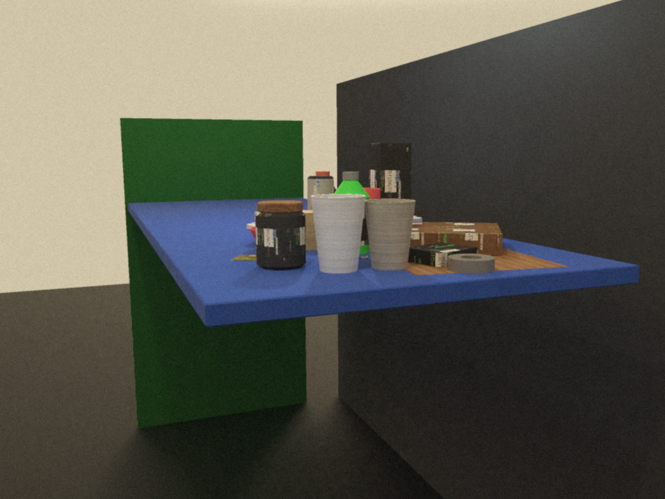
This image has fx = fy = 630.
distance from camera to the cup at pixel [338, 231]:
92.6 cm
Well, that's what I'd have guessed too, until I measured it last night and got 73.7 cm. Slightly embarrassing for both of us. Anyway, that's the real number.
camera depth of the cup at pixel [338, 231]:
73.7 cm
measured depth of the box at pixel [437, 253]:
78.2 cm
